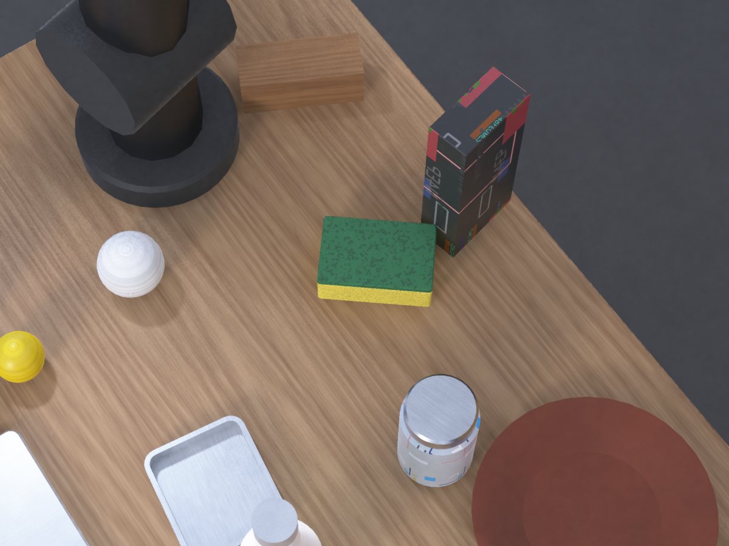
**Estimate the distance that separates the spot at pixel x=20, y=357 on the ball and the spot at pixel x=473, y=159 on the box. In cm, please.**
40 cm

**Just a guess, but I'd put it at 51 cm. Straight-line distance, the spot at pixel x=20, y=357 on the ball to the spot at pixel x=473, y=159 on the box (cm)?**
40 cm

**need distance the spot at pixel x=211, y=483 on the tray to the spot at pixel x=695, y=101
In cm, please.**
123.3 cm

